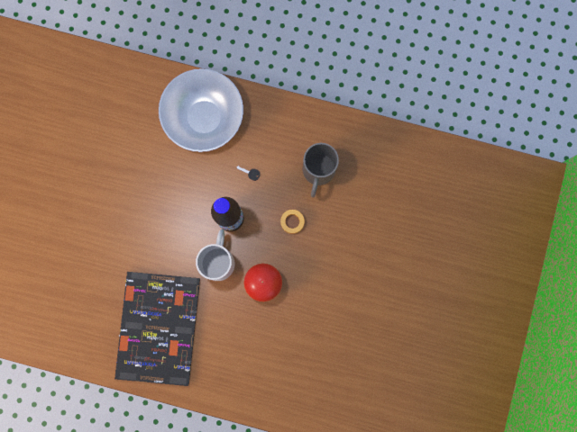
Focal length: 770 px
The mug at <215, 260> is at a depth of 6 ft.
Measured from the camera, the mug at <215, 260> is 6 ft away.
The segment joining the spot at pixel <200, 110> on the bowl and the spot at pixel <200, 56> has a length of 3 ft.
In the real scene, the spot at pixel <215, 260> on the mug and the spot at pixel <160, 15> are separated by 4 ft, point to point.
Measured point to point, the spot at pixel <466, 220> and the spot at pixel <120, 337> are 3 ft apart.
